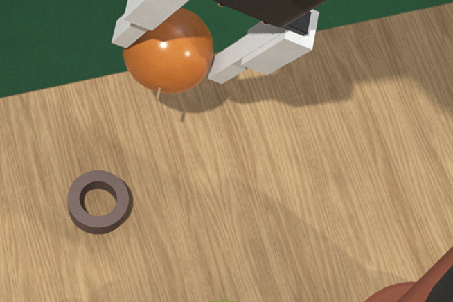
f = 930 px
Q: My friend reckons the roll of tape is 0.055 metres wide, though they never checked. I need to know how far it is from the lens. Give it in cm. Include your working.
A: True size ≈ 5.1 cm
Opposite edges: (68, 202), (128, 202)
Size in pixels = 128 − 68 = 60 px
Depth = focal length × true size ÷ size in pixels = 930 × 5.1 ÷ 60 = 79.0 cm
